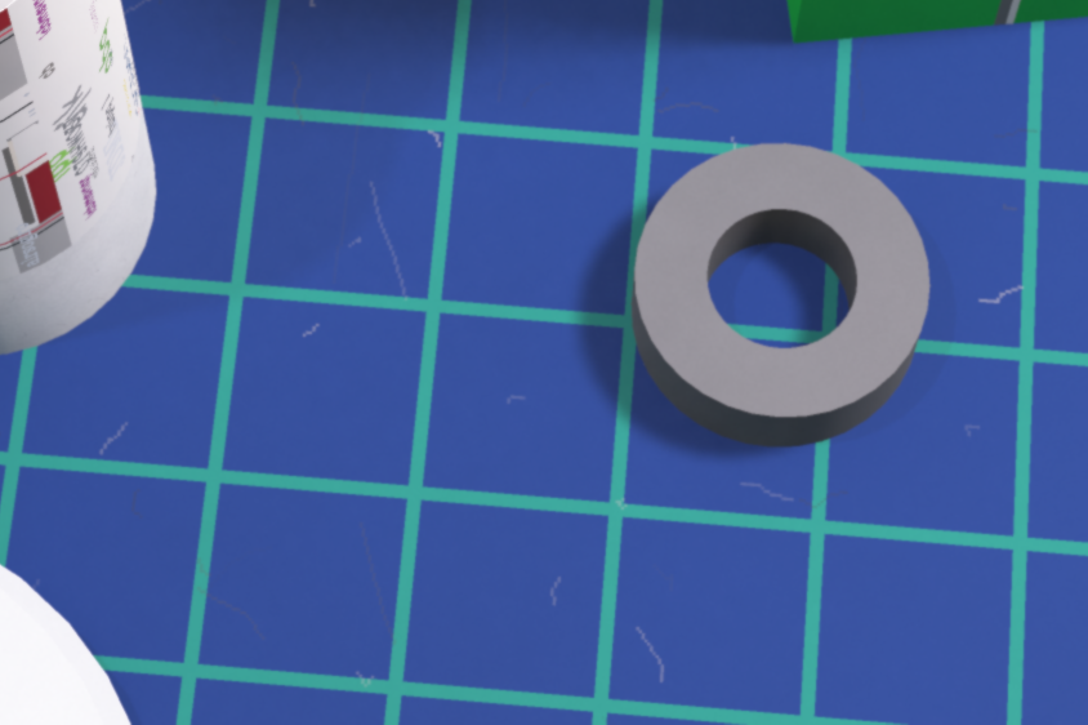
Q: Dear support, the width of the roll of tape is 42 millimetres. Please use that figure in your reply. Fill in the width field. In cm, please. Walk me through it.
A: Actual size ≈ 4.2 cm (as stated)
So the width is 4.2 cm.
